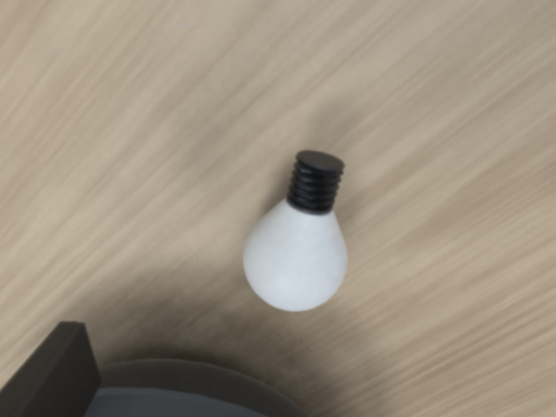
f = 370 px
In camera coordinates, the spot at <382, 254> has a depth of 13.1 cm.
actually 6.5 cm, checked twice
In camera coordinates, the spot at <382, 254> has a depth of 6.5 cm.
